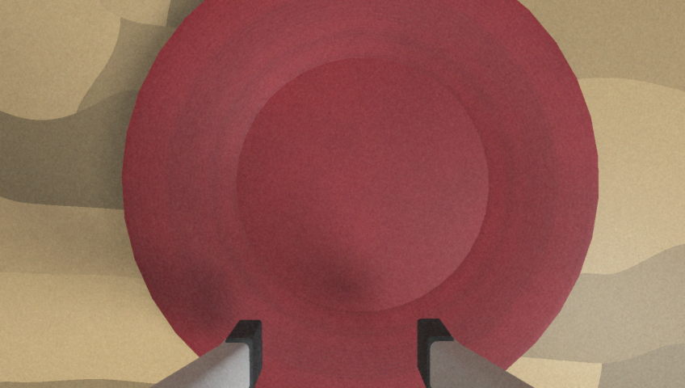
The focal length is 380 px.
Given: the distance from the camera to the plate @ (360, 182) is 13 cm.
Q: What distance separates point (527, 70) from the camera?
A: 12.4 cm
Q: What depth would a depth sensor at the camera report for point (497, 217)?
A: 13.1 cm
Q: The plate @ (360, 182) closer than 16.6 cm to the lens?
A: yes
